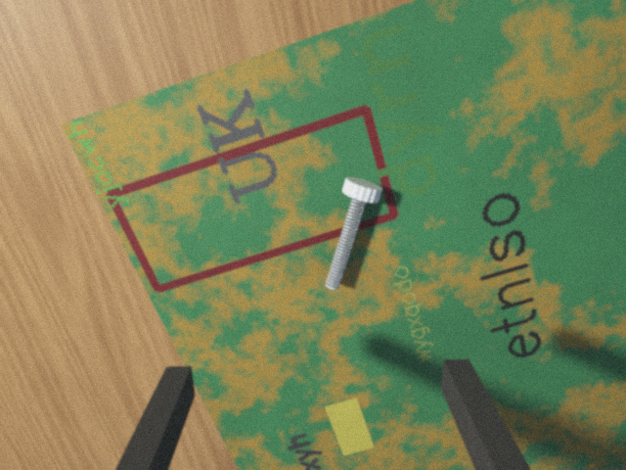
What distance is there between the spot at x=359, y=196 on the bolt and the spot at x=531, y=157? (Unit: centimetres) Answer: 7.2 cm.
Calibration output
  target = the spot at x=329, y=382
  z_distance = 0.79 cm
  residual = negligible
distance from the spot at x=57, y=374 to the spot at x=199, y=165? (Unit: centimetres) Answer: 12.1 cm.
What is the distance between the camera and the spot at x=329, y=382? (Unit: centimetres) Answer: That 0.79 cm doesn't fit this picture. I'd estimate 20.7 cm.
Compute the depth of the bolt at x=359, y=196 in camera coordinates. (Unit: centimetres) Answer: 16.1 cm.
